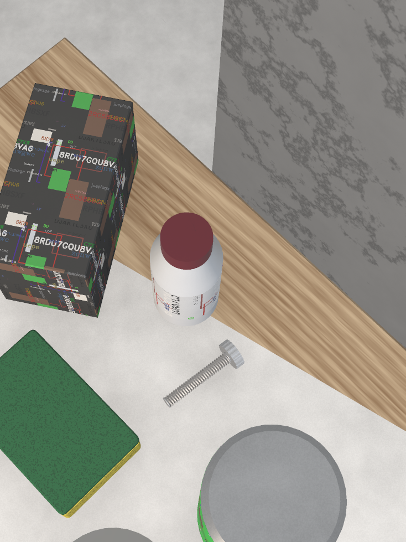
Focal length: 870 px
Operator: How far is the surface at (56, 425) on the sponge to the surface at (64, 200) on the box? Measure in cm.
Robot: 13.5 cm.
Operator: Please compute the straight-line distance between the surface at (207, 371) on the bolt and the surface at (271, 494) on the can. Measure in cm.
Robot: 13.4 cm.
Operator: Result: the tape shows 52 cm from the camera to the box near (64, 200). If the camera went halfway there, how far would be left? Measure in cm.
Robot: 26 cm.
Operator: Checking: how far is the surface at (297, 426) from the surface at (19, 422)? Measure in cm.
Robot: 17.4 cm.
